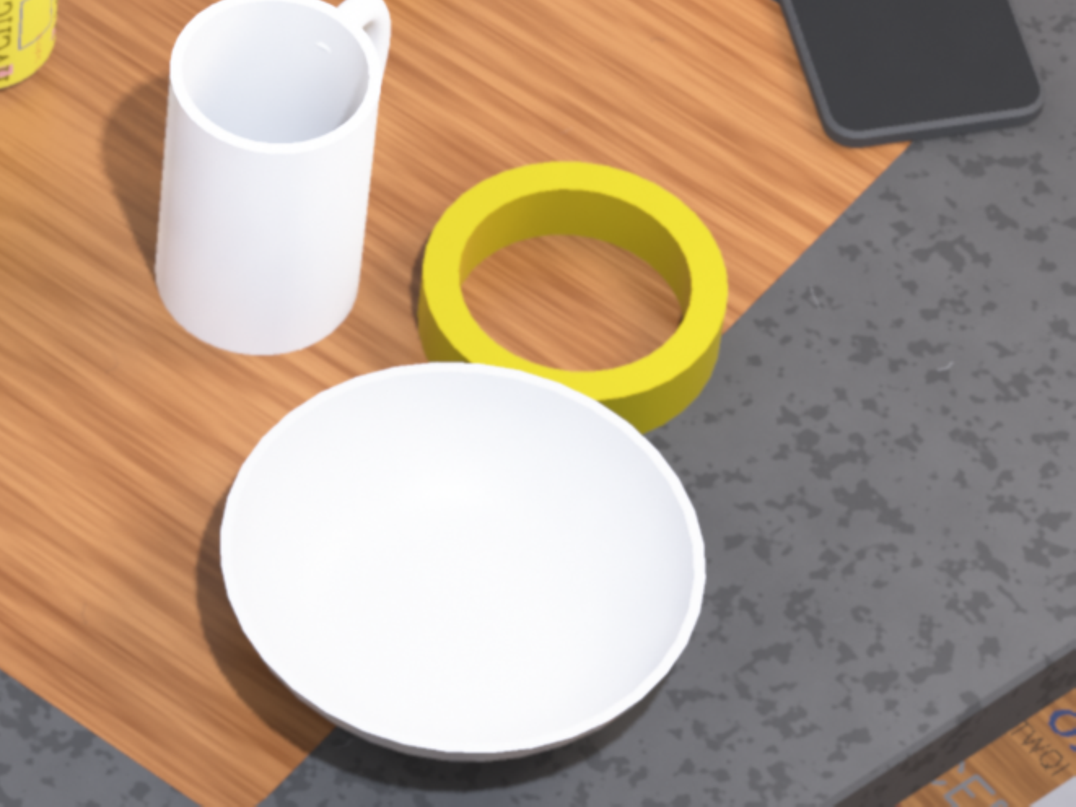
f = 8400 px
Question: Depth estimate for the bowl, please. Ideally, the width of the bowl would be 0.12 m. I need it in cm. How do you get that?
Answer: Actual size: about 15.1 cm
Endpoints: (222, 562), (702, 562)
Size in pixels = 702 - 222 = 480 px
Distance from the camera = focal length * actual size / size in pixels = 8400 * 15.1 / 480 = 264.2 cm
